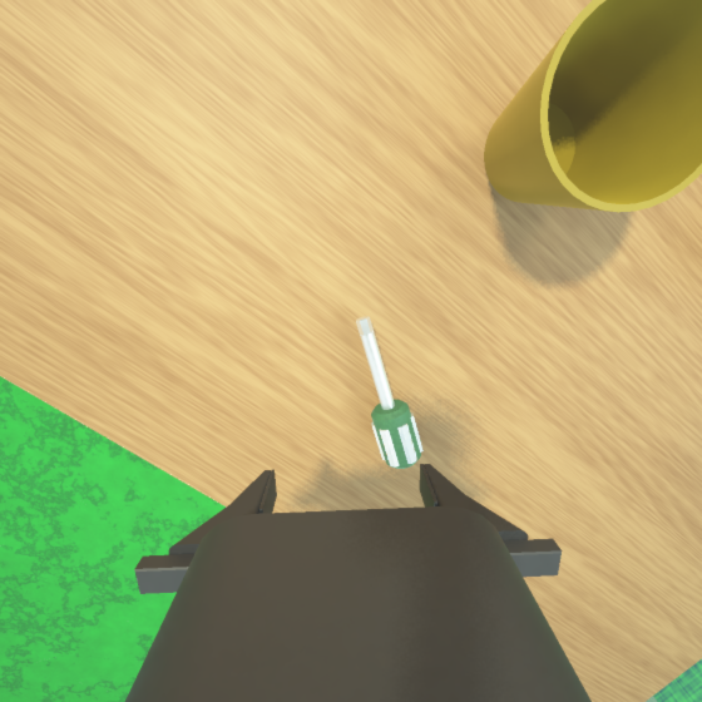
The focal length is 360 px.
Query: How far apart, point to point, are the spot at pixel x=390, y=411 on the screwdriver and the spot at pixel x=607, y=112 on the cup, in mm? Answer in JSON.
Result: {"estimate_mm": 203}
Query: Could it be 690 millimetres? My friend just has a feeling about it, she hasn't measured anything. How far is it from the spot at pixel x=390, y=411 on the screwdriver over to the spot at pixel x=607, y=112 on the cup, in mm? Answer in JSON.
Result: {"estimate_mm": 203}
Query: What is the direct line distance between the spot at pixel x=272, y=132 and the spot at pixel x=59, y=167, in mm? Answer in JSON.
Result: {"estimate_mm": 122}
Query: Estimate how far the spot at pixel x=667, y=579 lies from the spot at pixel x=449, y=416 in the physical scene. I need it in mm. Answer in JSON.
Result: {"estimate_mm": 268}
